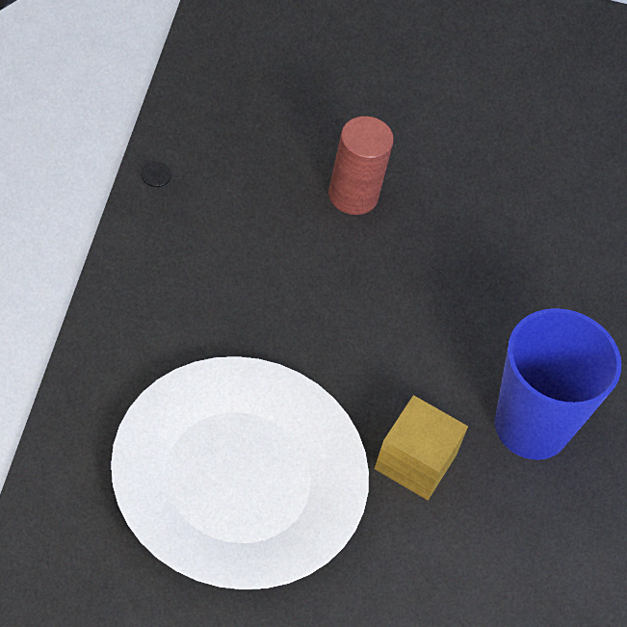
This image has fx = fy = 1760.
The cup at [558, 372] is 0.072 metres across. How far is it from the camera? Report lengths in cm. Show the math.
True span = 7.2 cm (from the question)
Edge pixels: (508, 347), (589, 416)
Apparent span = sqrt((589 - 508)**2 + (416 - 347)**2) = 106 px
Distance = focal length * true span / apparent span = 1760 * 7.2 / 106 = 119.5 cm
